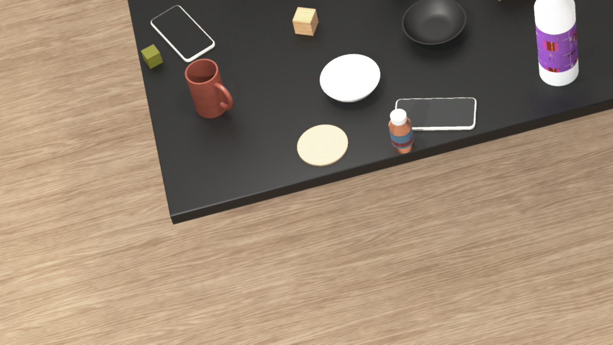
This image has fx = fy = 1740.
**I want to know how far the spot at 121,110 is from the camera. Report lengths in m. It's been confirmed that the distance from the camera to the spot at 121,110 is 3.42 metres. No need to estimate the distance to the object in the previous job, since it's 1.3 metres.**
3.42

